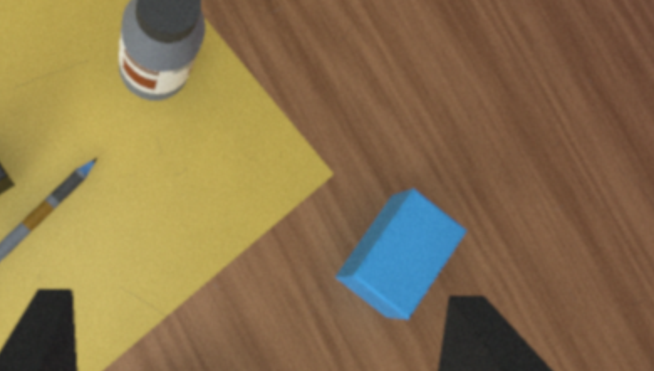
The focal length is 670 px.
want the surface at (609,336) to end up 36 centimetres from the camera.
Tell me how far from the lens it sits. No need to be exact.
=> Estimated at 45 centimetres.
